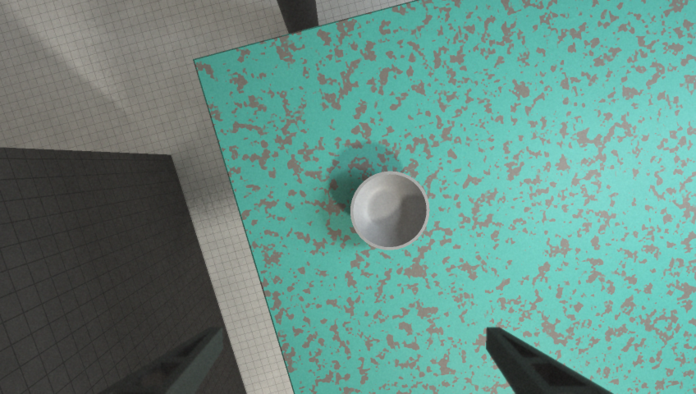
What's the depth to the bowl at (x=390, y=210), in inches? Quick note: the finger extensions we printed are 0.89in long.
15.1in
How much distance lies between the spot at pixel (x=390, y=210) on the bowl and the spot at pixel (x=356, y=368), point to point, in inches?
7.2in
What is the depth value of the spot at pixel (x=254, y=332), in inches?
45.2in
